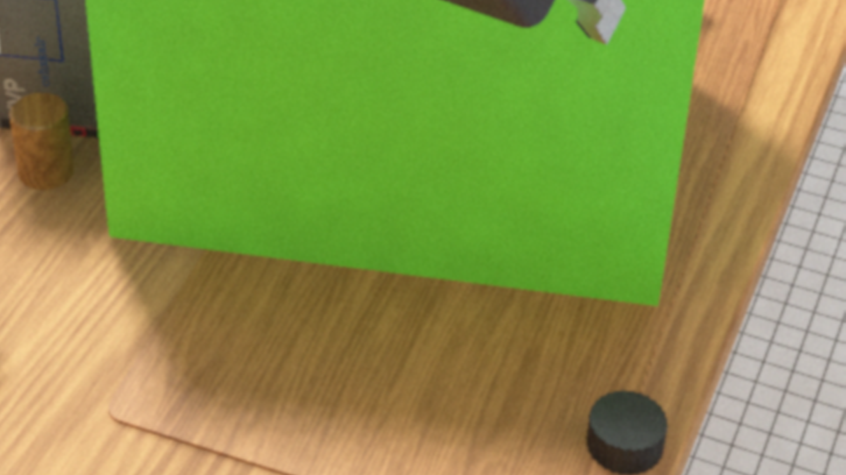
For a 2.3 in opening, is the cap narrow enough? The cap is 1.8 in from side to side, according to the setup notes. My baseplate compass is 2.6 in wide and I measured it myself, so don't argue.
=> yes
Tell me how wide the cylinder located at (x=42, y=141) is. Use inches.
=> 1.5
